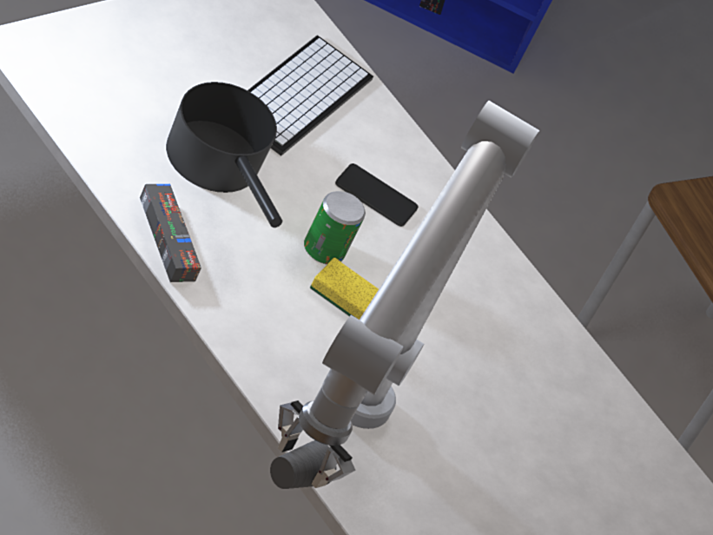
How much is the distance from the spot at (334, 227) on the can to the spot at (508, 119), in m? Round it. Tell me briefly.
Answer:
0.7 metres
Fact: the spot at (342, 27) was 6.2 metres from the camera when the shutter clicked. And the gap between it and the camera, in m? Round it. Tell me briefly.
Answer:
According to the information above, 6.2 metres.
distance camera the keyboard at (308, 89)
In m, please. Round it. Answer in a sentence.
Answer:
The depth is 4.8 metres.
